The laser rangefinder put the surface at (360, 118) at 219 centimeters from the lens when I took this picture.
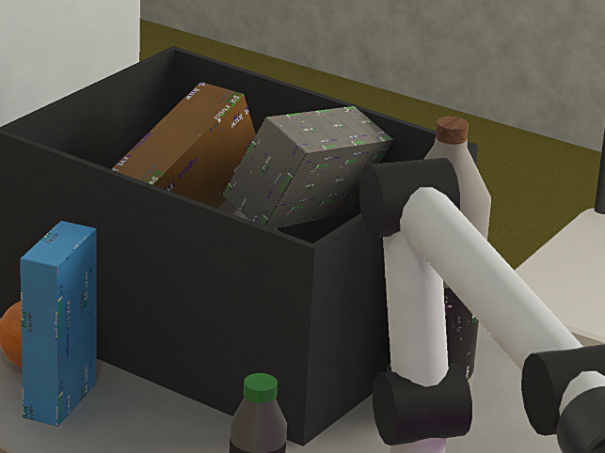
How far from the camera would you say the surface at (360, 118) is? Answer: 219 centimeters
